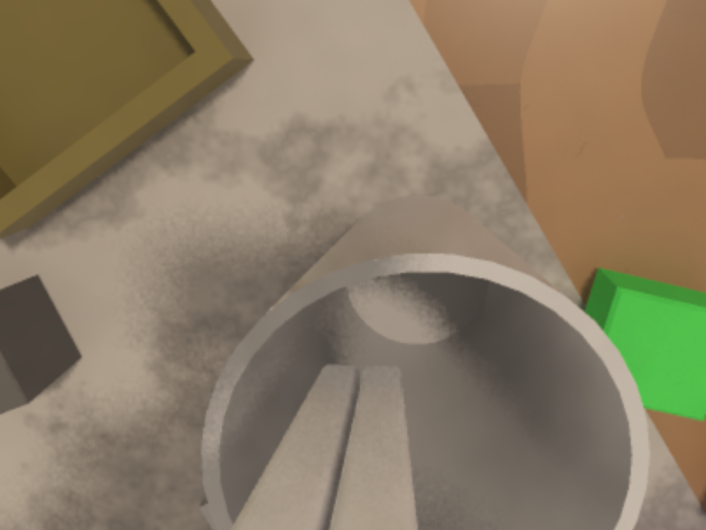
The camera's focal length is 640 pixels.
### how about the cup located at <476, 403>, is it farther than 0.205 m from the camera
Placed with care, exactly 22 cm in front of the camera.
Yes

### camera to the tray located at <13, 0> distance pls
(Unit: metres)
0.243

